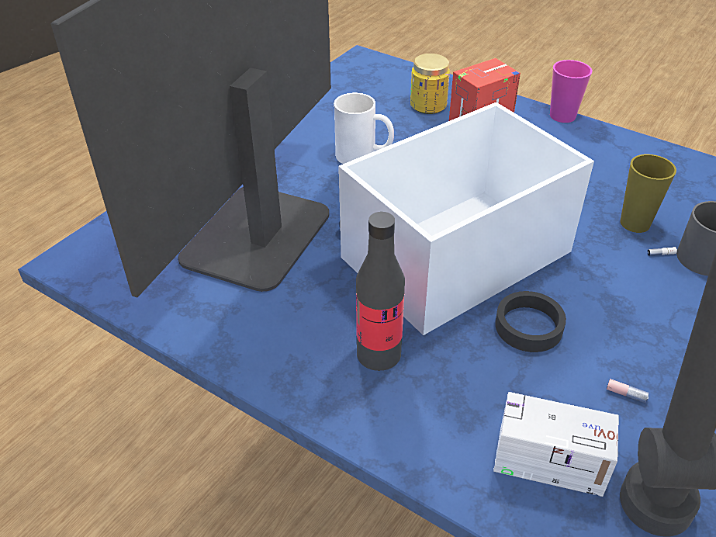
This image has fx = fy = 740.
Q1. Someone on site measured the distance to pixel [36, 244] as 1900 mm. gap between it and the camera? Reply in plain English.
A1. Measured from the camera, pixel [36, 244] is 1900 mm away.

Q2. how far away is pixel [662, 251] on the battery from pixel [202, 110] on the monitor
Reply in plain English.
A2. Straight-line distance, pixel [202, 110] on the monitor to pixel [662, 251] on the battery: 645 mm.

